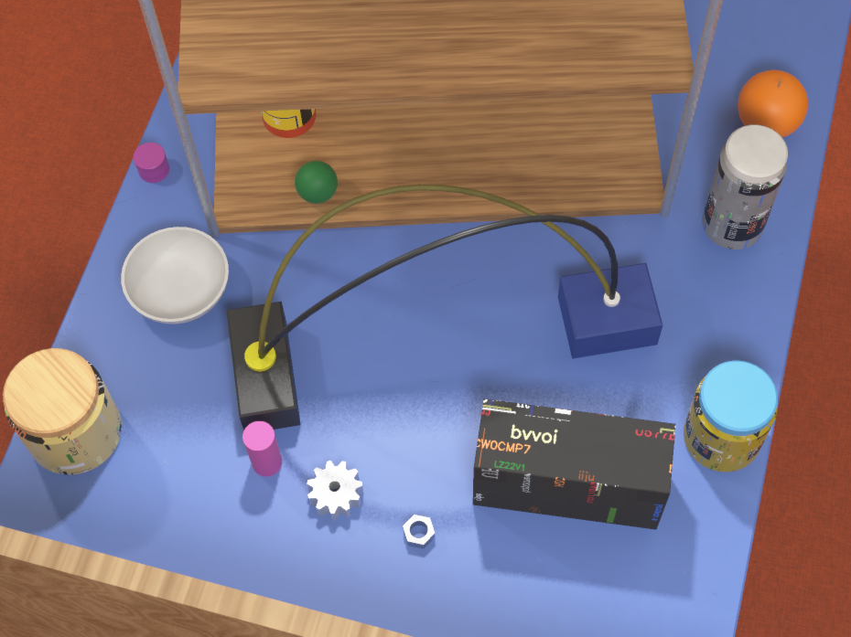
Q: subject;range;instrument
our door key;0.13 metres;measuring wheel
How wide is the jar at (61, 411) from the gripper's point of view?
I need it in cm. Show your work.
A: Distance ≈ 133.4 cm
Edges: (17, 435), (106, 388)
Span in pixels = √((106 - 17)² + (435 - 388)²) = 101 px
Focal length ≈ 1510 px
Actual span = distance · span in pixels / focal length = 133.4 · 101 / 1510 = 8.9 cm
